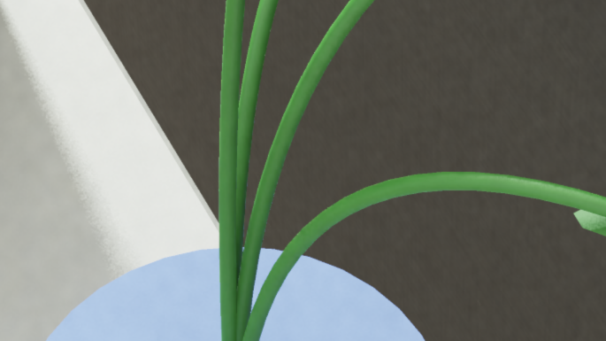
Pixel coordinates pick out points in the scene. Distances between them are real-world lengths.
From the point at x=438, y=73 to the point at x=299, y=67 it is 181 millimeters.
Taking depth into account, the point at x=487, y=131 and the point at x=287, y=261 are 481 millimeters apart.
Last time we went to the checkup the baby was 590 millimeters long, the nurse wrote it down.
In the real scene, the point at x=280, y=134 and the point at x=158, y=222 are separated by 254 millimeters, point to point.
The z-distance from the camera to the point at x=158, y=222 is 1036 millimeters.
